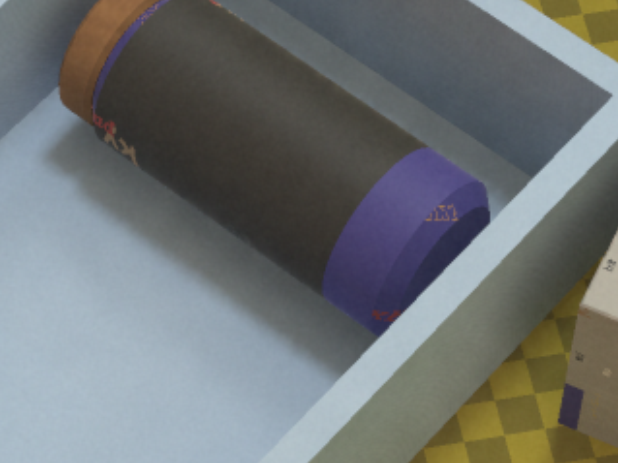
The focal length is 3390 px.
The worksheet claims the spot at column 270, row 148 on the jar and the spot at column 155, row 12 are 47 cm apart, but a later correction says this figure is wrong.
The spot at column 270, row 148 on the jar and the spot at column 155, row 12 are 7 cm apart.
